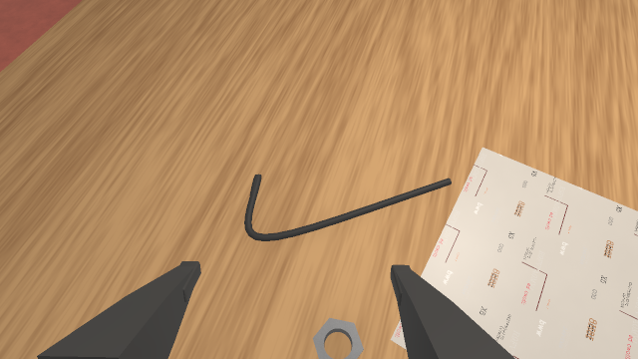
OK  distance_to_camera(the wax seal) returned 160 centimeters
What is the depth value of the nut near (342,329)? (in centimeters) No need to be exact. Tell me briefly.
Maybe 26 centimeters.
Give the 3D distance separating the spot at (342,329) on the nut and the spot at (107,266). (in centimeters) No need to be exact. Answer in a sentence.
I get 21 centimeters.
